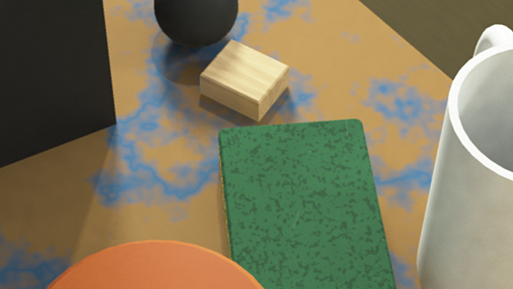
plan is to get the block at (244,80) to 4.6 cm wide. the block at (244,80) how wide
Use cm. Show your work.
Depth ≈ 57.8 cm
Endpoints: (210, 62), (278, 96)
Apparent span = √((278 − 210)² + (96 − 62)²) = 76 px
Focal length ≈ 1270 px
True span = depth × apparent span / focal length = 57.8 × 76 / 1270 = 3.5 cm
